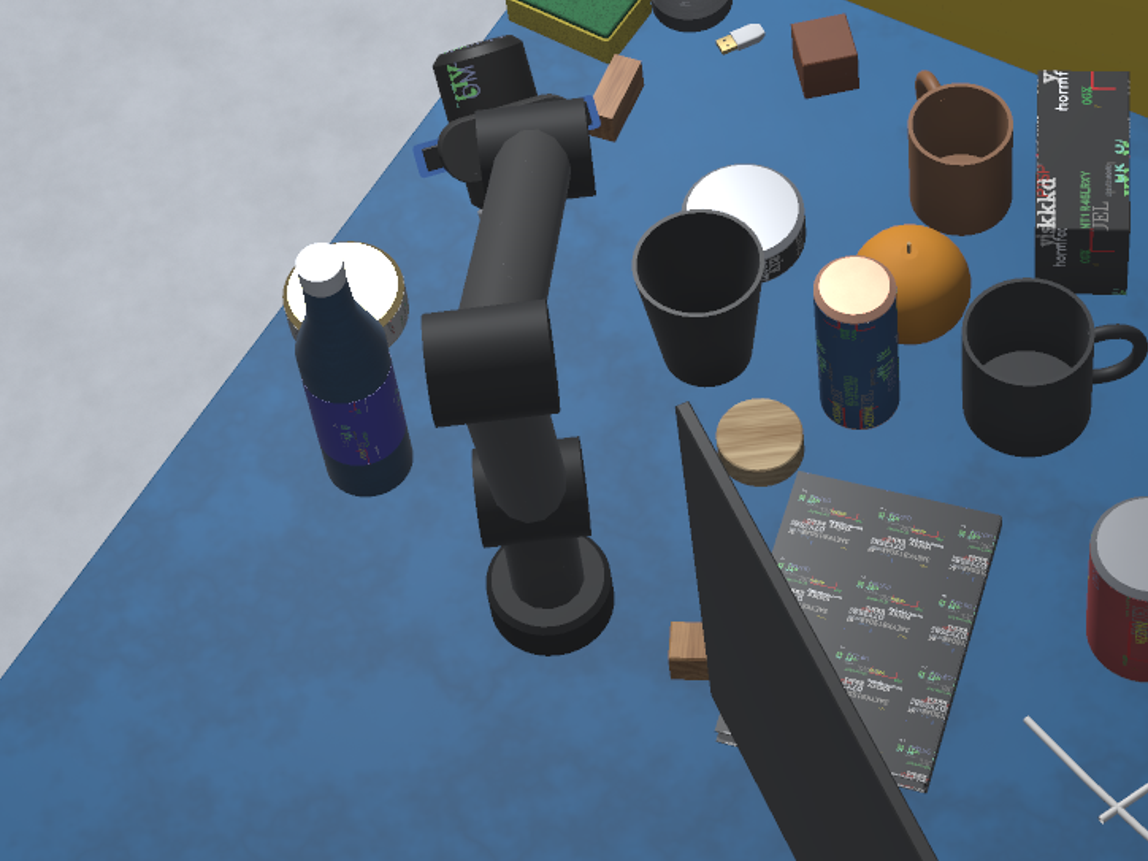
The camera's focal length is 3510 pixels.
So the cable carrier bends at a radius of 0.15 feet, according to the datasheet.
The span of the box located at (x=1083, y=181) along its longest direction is 0.5 feet.
